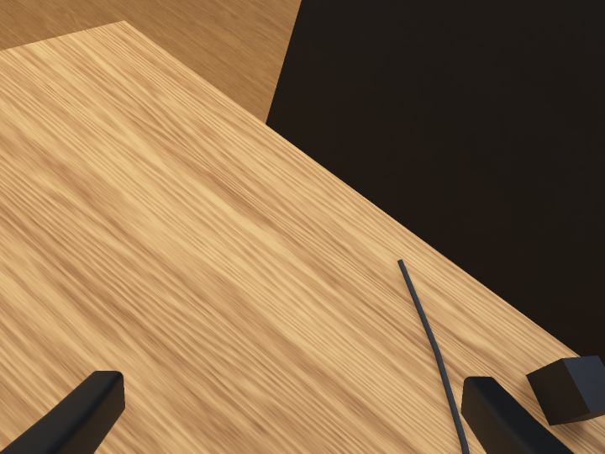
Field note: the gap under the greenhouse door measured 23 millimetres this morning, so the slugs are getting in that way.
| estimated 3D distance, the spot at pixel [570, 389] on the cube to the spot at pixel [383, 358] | 111 millimetres |
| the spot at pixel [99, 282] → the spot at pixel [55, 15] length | 2089 millimetres |
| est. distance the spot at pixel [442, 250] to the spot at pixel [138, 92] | 575 millimetres |
